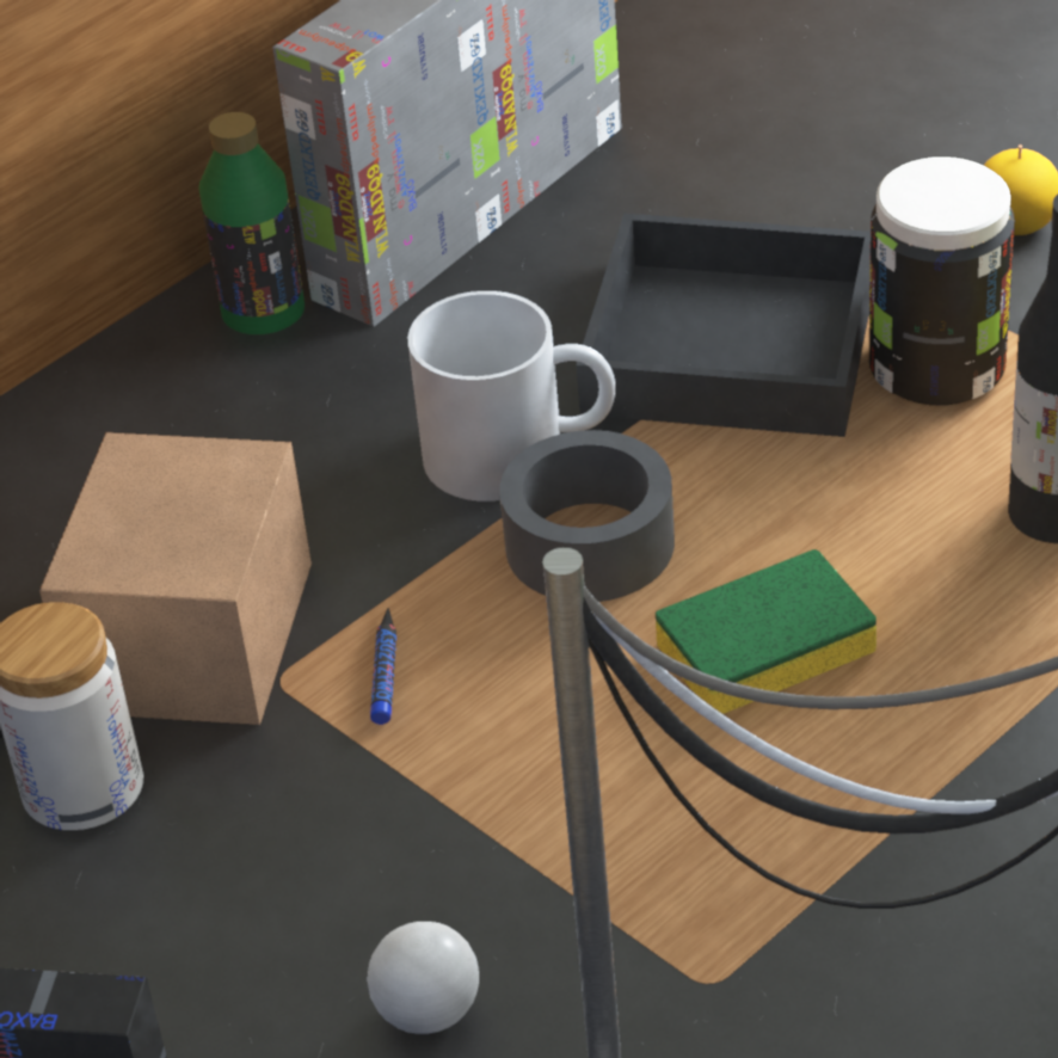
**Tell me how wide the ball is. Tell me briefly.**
Something like 0.06 m.

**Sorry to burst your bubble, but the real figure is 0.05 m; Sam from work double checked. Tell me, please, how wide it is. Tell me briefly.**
0.05 m wide.

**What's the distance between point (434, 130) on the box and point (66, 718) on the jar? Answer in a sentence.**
I get 0.49 m.

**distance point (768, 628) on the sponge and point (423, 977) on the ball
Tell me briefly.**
Straight line: 0.29 m.

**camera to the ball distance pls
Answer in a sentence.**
The camera is 1.27 m from the ball.

